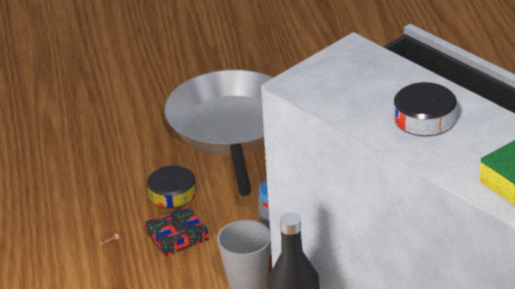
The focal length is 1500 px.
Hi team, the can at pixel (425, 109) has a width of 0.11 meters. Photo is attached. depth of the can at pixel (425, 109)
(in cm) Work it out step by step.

Real size ≈ 11.0 cm (as stated)
Endpoints: (393, 109), (456, 109)
Size in pixels = 456 − 393 = 63 px
Distance from the camera = focal length × real size / size in pixels = 1500 × 11.0 / 63 = 261.9 cm
